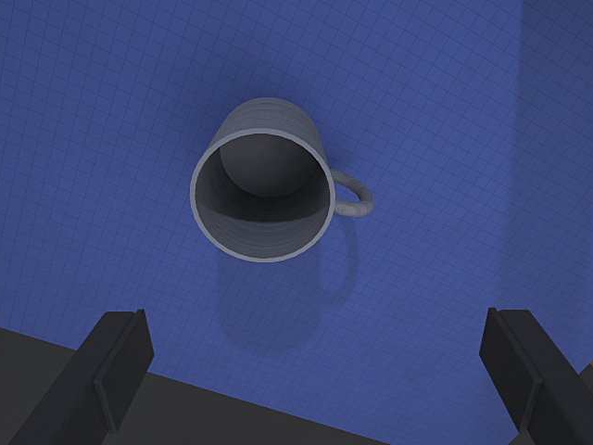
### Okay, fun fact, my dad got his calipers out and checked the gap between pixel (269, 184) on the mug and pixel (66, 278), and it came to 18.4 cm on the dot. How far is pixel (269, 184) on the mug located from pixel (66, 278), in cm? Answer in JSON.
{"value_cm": 18.4}

